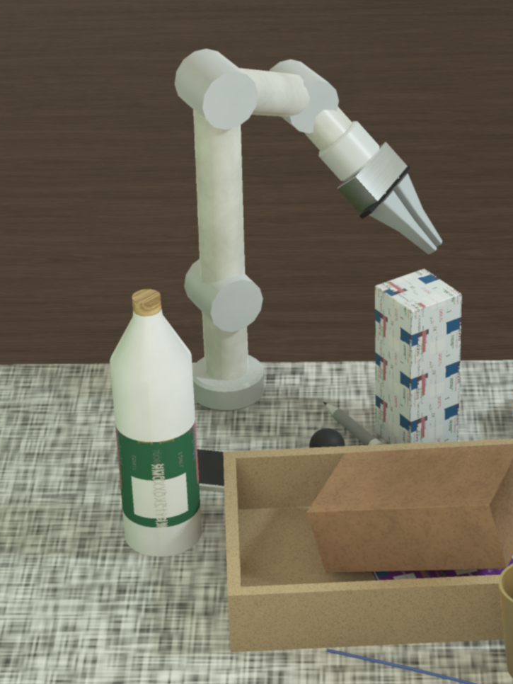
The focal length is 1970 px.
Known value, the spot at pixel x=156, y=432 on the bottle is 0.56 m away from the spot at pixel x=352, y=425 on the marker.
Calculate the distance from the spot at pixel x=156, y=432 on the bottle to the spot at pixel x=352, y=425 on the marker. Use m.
I get 0.56 m.
